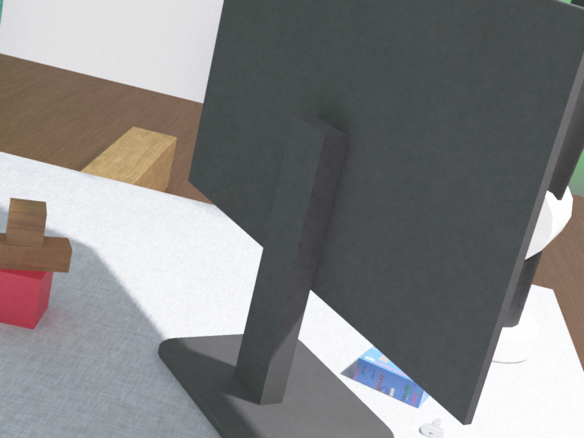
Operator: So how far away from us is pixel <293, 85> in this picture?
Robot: 949 mm.
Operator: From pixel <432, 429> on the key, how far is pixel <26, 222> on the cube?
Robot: 450 mm.
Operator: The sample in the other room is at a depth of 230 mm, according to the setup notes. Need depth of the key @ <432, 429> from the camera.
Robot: 987 mm.
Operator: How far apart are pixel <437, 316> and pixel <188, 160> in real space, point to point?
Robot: 3579 mm.
